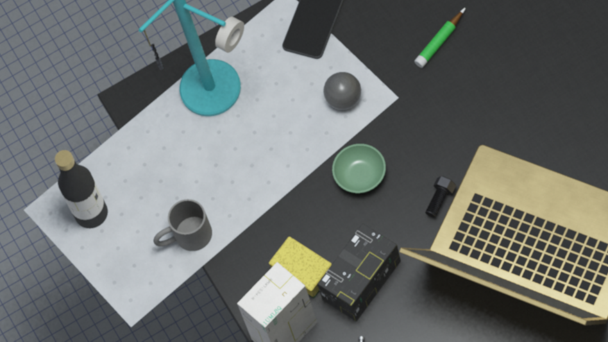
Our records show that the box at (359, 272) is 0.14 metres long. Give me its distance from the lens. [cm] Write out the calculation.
Real size ≈ 14.0 cm (as stated)
Opposite edges: (334, 306), (384, 237)
Size in pixels = √((384 − 334)² + (306 − 237)²) = 85 px
Focal length ≈ 2510 px
Distance = focal length × real size ÷ size in pixels = 2510 × 14.0 ÷ 85 = 413.4 cm
